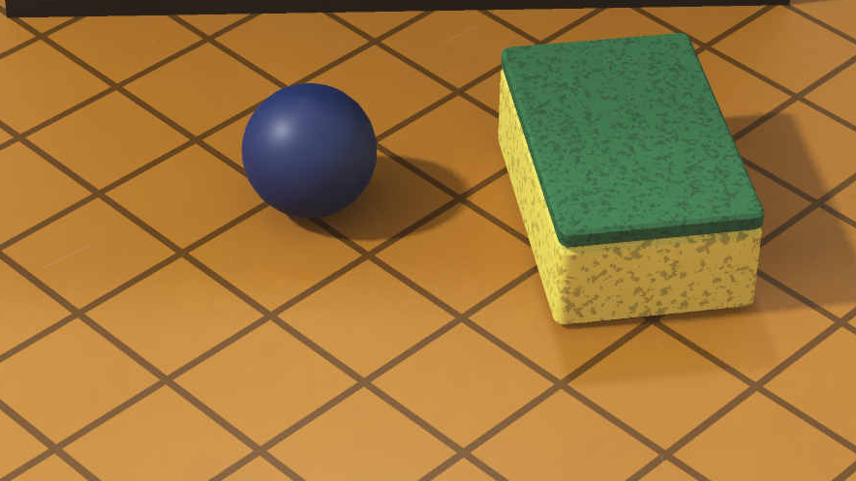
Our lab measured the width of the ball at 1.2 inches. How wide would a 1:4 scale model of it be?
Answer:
0.3 inches
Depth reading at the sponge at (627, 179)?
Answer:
approximately 22 inches
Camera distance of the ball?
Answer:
approximately 22.3 inches
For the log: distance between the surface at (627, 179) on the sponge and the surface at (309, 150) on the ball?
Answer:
approximately 2.8 inches
